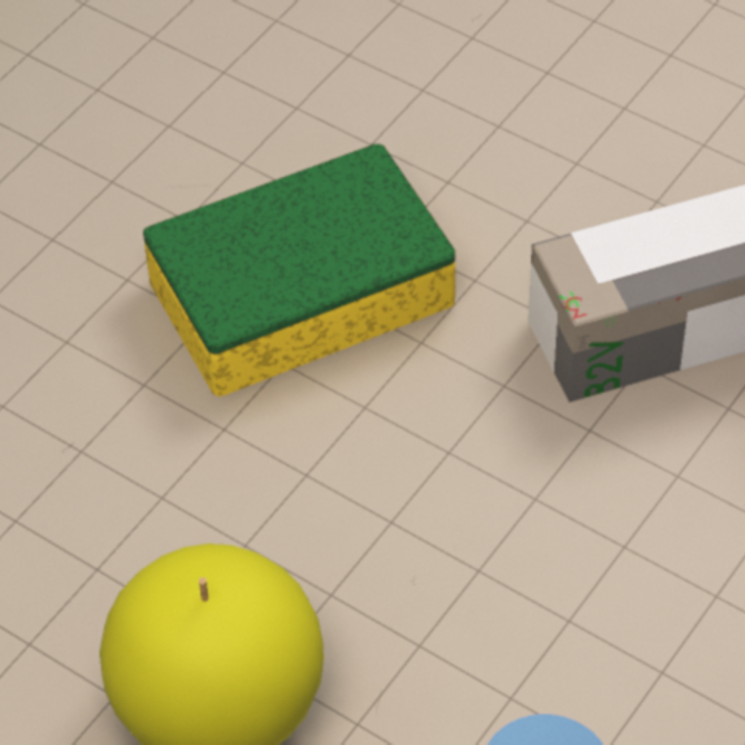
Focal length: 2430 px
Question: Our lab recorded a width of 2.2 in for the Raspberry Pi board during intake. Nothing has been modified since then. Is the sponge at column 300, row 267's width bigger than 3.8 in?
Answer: No

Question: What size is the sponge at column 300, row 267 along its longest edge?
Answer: ~4.1 in

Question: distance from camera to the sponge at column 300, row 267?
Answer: ~35.6 in

